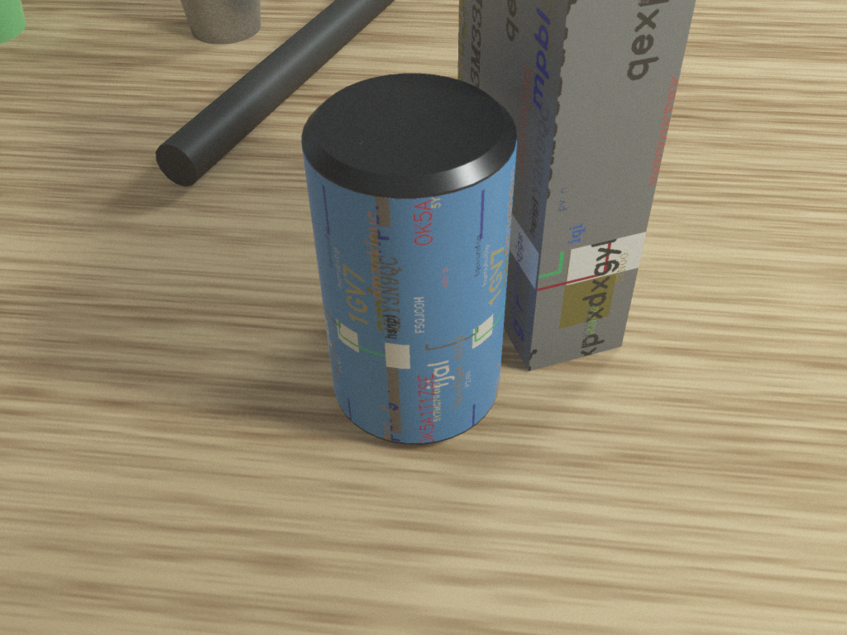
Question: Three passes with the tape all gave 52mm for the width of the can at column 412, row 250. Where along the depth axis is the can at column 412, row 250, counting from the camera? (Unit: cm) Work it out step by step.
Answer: Physical span = 5.2 cm, as given
Opposite edges: (317, 259), (508, 259)
Apparent span = 508 − 317 = 191 px
Focal length ≈ 850 px
Distance = focal length × physical span ÷ apparent span = 850 × 5.2 ÷ 191 = 23.1 cm
